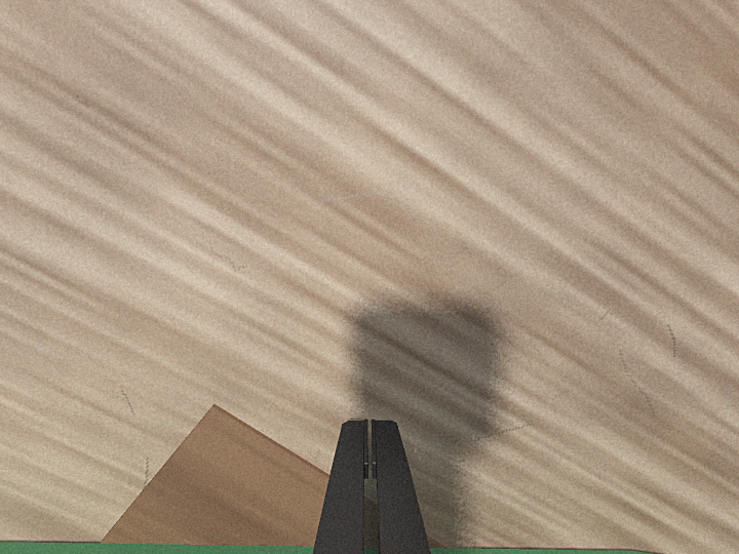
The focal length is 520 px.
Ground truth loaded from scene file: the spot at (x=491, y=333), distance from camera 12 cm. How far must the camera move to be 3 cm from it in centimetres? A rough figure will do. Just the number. 9
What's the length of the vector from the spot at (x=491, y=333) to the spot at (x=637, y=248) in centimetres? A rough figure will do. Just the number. 4
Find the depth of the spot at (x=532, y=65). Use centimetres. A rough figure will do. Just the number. 10
